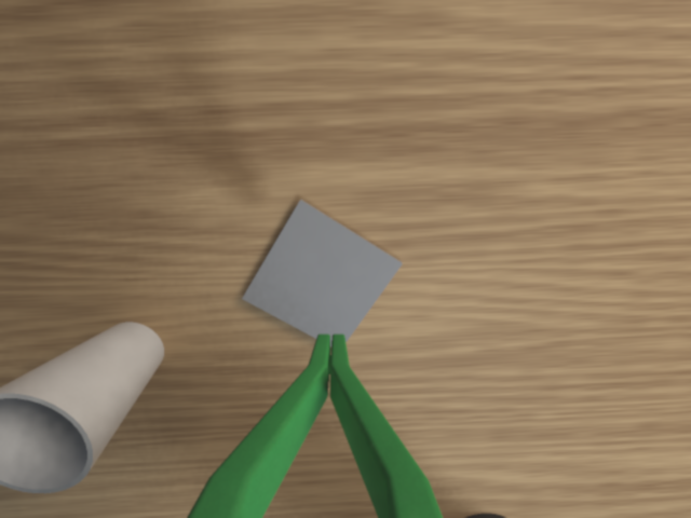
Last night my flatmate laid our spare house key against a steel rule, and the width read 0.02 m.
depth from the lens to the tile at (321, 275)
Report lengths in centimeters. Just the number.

24.1

